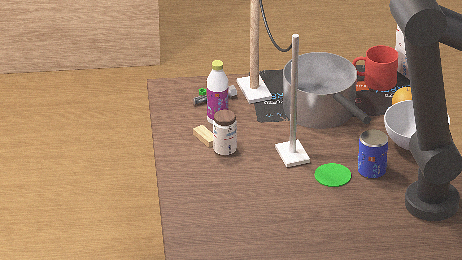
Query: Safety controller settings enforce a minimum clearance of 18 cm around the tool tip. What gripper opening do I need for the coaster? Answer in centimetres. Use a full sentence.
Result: The physical width of the coaster comes out to 9 cm.
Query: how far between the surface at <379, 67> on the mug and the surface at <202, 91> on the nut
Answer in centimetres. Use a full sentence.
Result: A string stretched from the surface at <379, 67> on the mug to the surface at <202, 91> on the nut would measure 49 cm.
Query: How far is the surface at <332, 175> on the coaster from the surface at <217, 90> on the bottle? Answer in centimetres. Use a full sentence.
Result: The distance from the surface at <332, 175> on the coaster to the surface at <217, 90> on the bottle is 39 cm.
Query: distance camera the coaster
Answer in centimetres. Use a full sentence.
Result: The depth at the coaster is 462 cm.
